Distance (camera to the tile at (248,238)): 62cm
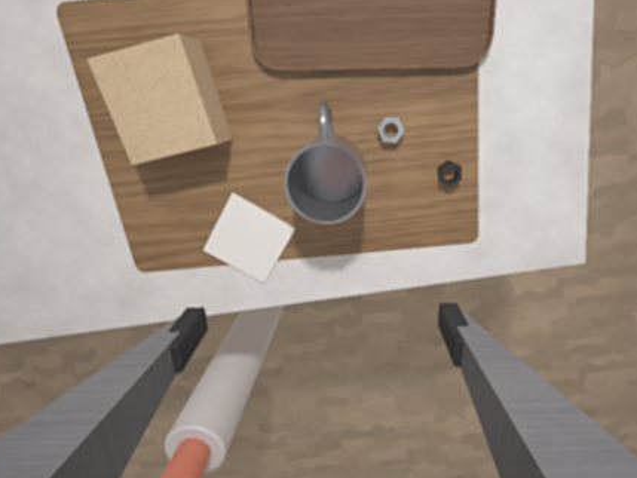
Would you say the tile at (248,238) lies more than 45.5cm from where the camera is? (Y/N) Y.
